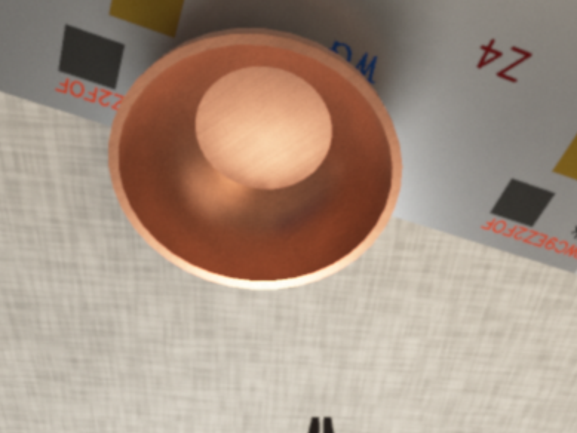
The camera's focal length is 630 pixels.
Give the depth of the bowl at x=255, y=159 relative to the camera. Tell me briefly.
It's about 229 millimetres away.
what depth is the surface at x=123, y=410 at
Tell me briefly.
Maybe 319 millimetres.
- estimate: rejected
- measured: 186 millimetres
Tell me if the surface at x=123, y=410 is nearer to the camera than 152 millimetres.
No.
